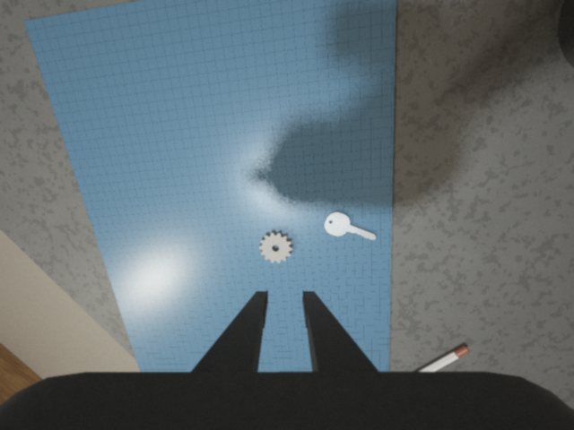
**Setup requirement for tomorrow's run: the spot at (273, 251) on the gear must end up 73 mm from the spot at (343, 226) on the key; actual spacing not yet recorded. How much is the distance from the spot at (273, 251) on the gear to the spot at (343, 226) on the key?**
approx 72 mm

